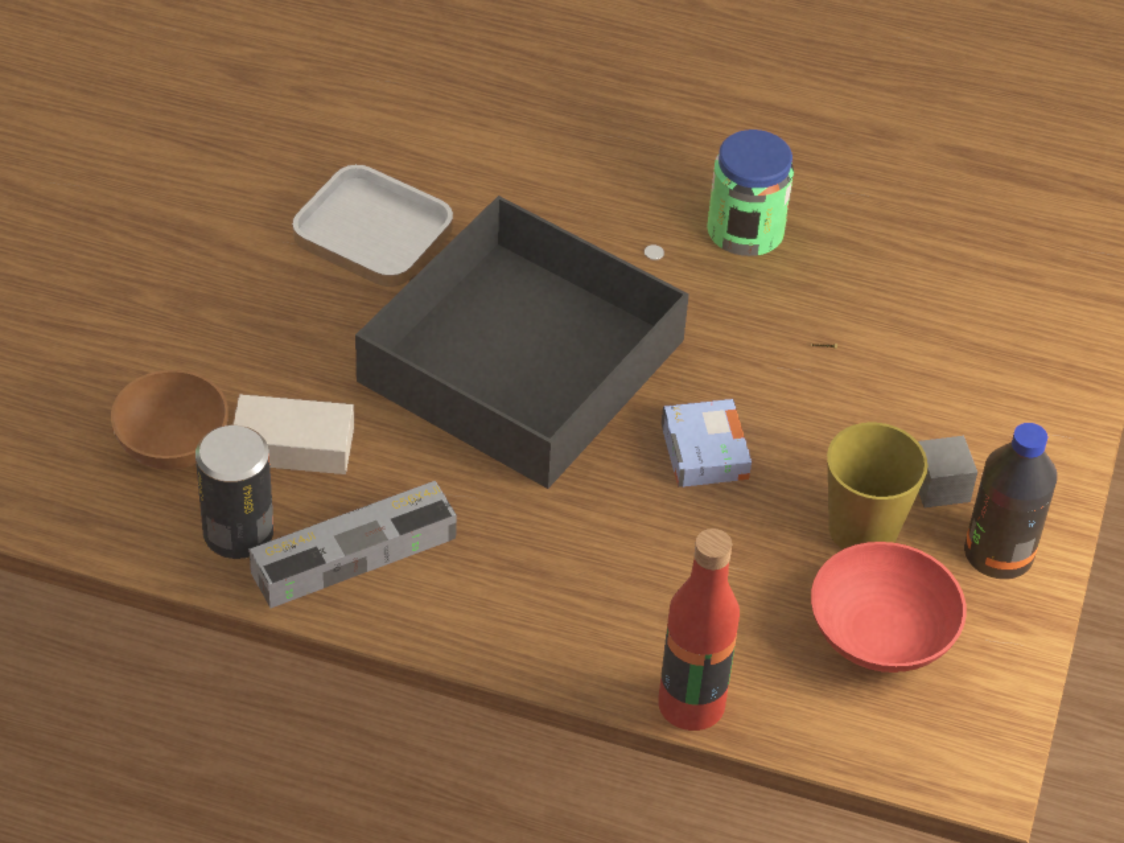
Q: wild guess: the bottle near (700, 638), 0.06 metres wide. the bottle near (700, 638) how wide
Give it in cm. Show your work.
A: Depth ≈ 227.0 cm
Edge pixels: (668, 624), (736, 634)
Size in pixels = √((736 - 668)² + (634 - 624)²) = 69 px
Focal length ≈ 2670 px
Real size = depth · size in pixels / focal length = 227.0 · 69 / 2670 = 5.9 cm
